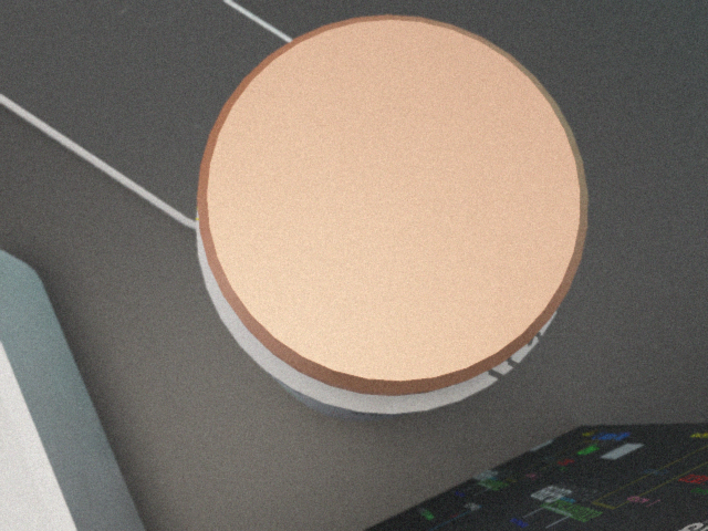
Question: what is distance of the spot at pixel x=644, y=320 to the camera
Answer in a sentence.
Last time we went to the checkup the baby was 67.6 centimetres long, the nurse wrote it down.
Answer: The camera is separated from the spot at pixel x=644, y=320 by 29.8 centimetres.

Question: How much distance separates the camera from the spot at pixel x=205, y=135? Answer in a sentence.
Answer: The camera sees the spot at pixel x=205, y=135 at a depth of 29.7 centimetres.

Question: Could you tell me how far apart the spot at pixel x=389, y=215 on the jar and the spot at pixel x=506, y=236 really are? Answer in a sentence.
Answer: A string stretched from the spot at pixel x=389, y=215 on the jar to the spot at pixel x=506, y=236 would measure 2 centimetres.

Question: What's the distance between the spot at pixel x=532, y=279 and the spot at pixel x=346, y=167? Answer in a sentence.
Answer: A straight line from the spot at pixel x=532, y=279 to the spot at pixel x=346, y=167 would be 3.7 centimetres long.

